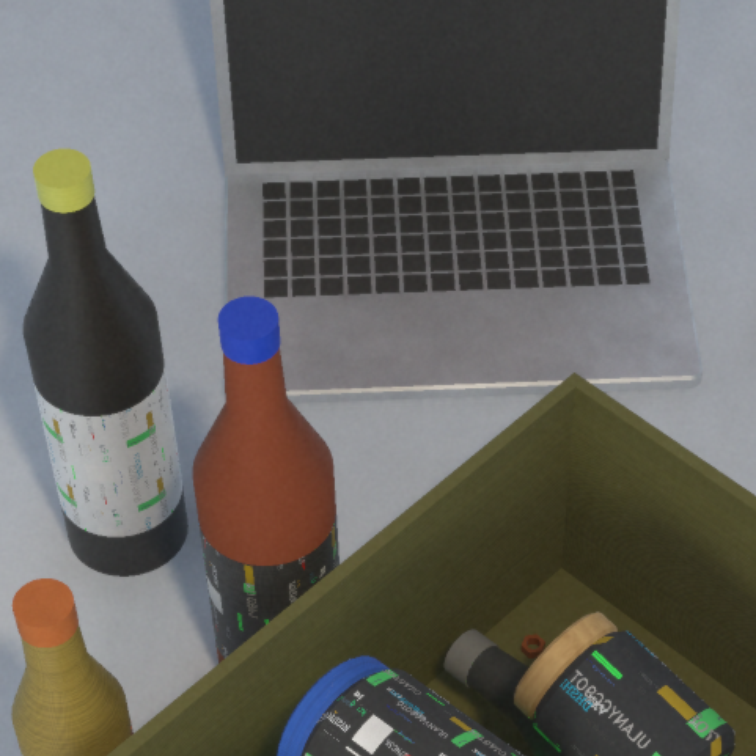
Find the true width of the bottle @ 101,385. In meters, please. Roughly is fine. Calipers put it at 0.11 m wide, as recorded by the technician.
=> The stated value is 0.11 m.
